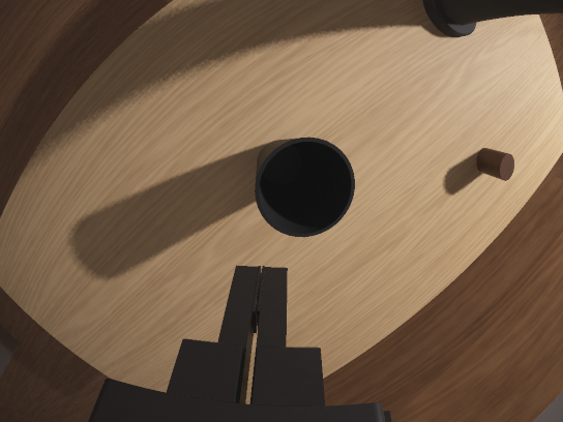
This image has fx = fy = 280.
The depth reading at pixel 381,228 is 35 centimetres.
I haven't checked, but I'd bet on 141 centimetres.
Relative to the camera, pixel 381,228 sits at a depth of 35 centimetres.
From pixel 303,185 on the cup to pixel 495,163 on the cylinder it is 29 centimetres.
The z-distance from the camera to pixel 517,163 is 37 centimetres.
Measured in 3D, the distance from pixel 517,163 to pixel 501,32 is 24 centimetres.
